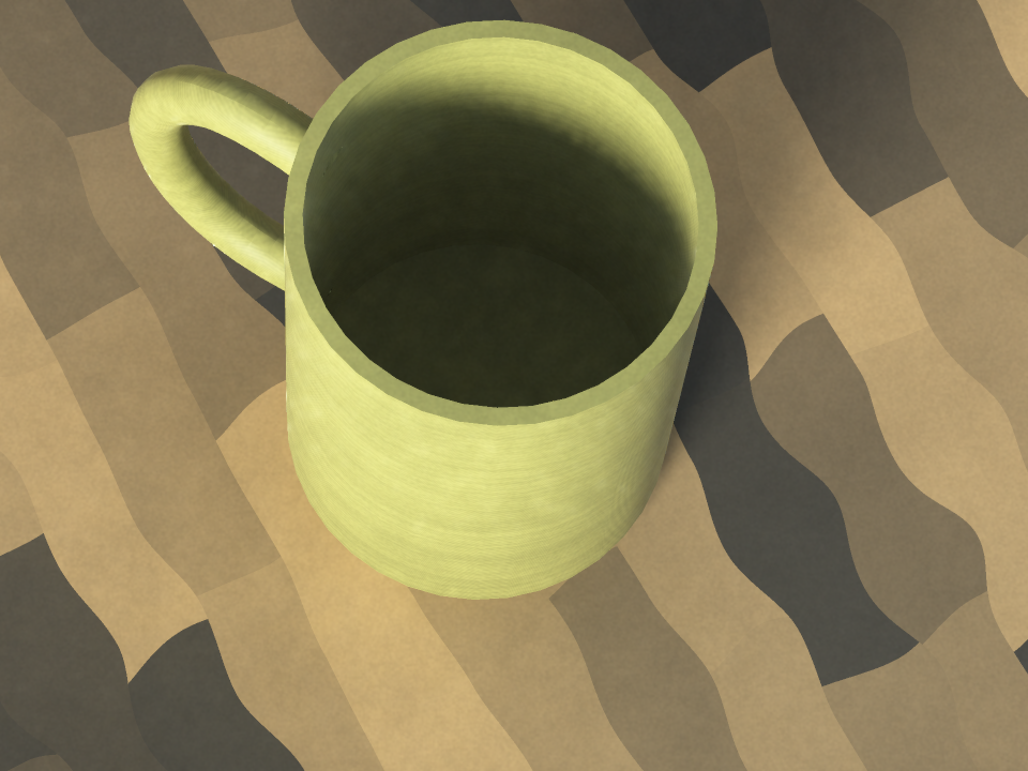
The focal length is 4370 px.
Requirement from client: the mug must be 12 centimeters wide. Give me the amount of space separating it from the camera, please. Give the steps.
Actual span ≈ 8.1 cm
Endpoints: (286, 363), (704, 155)
Span in pixels = √((704 − 286)² + (363 − 155)²) = 467 px
Distance = focal length × actual span ÷ span in pixels = 4370 × 8.1 ÷ 467 = 75.8 cm
